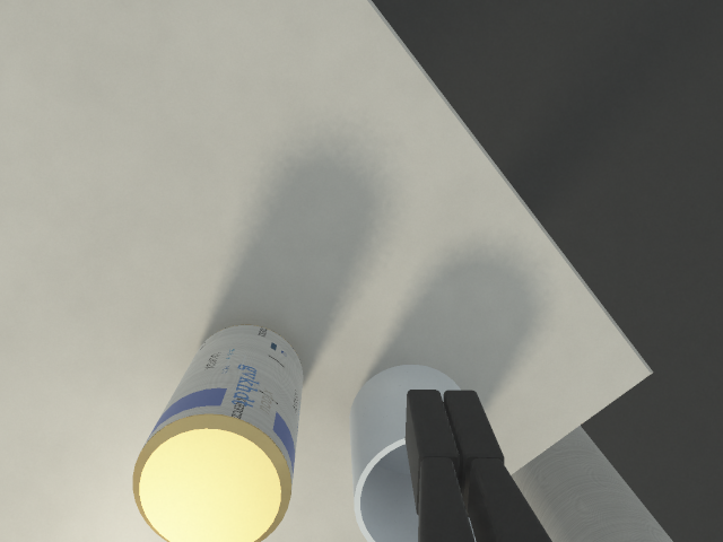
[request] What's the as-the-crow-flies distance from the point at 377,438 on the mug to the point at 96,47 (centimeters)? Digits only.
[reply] 24.9
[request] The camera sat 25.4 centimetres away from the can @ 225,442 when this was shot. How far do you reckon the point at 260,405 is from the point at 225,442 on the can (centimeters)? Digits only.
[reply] 2.7
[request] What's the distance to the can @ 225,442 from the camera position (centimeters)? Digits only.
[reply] 25.4
